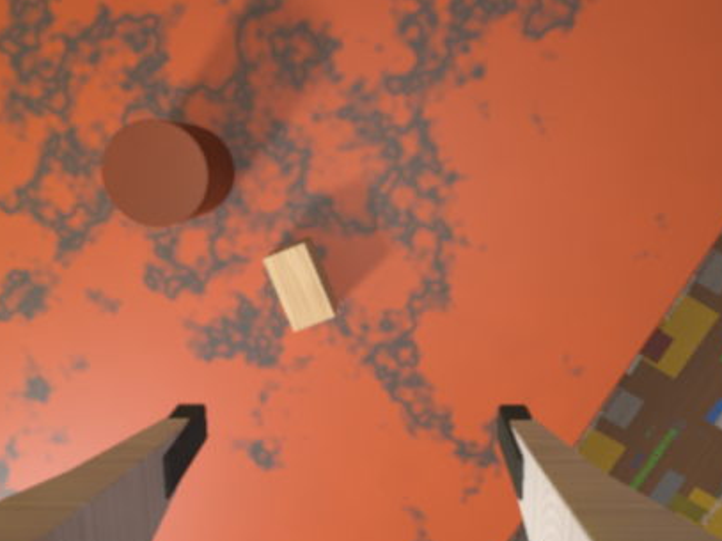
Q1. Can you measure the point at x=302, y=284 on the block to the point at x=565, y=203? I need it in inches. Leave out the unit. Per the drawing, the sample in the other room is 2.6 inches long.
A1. 4.8

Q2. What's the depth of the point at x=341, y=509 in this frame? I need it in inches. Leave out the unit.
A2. 11.7

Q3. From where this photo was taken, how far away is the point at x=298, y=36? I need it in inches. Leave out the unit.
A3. 10

